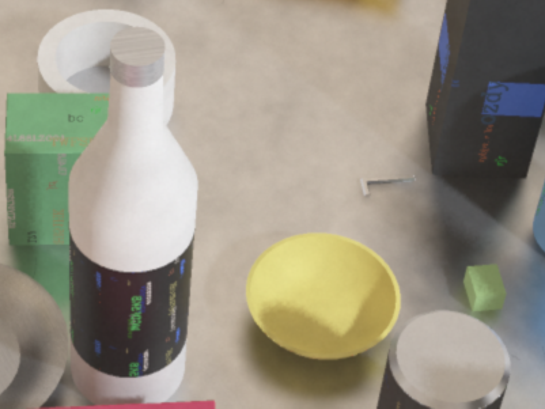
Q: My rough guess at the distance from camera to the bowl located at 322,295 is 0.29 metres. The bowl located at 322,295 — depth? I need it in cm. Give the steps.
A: Actual size ≈ 10.4 cm
Edge pixels: (246, 296), (398, 296)
Size in pixels = 398 − 246 = 152 px
Focal length ≈ 1770 px
Depth = focal length × actual size ÷ size in pixels = 1770 × 10.4 ÷ 152 = 121.1 cm
